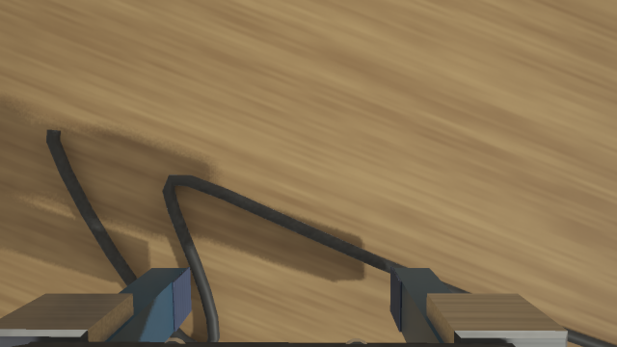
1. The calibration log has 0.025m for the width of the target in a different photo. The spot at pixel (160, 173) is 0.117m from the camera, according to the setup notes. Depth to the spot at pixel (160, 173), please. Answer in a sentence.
The spot at pixel (160, 173) sits 0.117m from the camera.
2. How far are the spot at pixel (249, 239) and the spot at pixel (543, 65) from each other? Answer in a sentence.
The direct distance between the spot at pixel (249, 239) and the spot at pixel (543, 65) works out to 0.102m.
